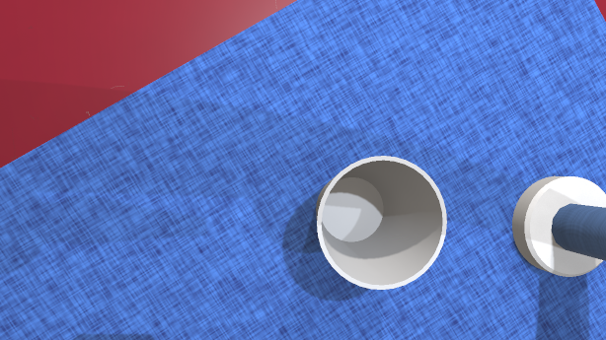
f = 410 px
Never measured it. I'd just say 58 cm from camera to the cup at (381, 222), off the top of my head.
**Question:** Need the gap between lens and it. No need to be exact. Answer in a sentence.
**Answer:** The camera sees the cup at (381, 222) at a depth of 36 cm.

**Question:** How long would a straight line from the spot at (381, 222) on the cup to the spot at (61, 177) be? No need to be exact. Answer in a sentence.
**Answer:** From the spot at (381, 222) on the cup to the spot at (61, 177) it is 27 cm.

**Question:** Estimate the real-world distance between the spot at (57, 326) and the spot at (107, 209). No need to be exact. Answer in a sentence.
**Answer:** A straight line from the spot at (57, 326) to the spot at (107, 209) would be 10 cm long.

